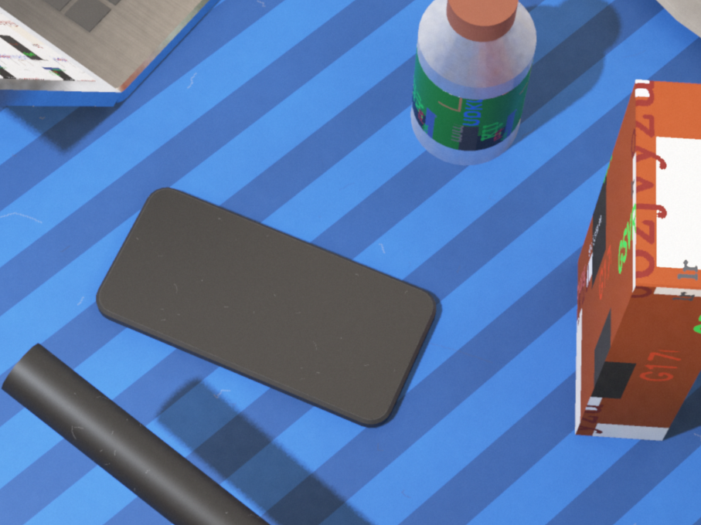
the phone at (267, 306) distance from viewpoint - 32 in.
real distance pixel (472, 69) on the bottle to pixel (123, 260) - 7 in.
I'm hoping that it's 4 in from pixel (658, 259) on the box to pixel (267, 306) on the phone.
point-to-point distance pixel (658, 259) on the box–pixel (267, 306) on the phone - 9 in.
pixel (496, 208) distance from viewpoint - 33 in.
